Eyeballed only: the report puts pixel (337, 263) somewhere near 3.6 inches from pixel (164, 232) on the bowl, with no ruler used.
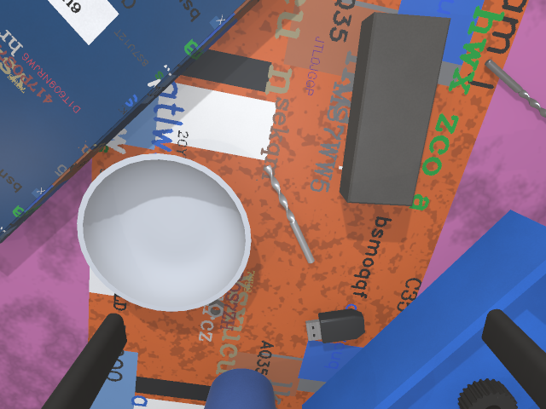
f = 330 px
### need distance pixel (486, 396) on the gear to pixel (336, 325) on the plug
approximately 4.7 inches

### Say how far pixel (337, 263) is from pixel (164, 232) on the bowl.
approximately 4.2 inches

